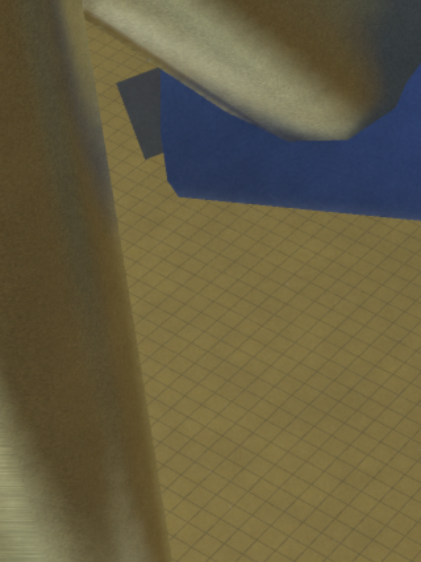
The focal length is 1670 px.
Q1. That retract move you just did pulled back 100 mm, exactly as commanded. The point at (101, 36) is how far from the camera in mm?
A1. 2928 mm

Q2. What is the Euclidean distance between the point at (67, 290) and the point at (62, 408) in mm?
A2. 42 mm

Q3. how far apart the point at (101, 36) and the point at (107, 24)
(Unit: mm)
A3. 2553 mm

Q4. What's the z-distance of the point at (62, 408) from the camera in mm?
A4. 432 mm

